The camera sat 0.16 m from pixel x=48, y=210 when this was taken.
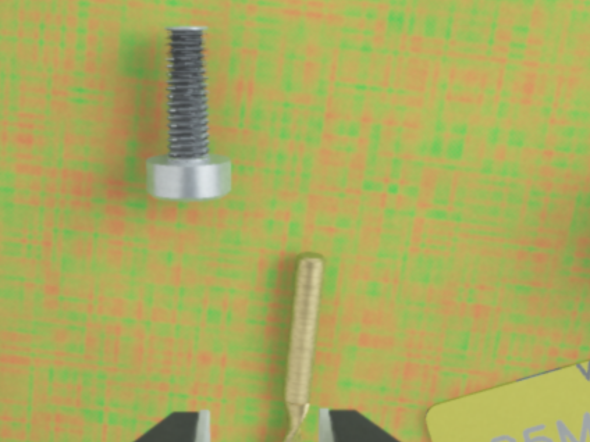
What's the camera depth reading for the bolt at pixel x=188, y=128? roughly 0.146 m
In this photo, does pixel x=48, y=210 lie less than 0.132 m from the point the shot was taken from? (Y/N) N
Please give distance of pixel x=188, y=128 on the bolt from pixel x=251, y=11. roughly 0.026 m
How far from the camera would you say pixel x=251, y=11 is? roughly 0.152 m
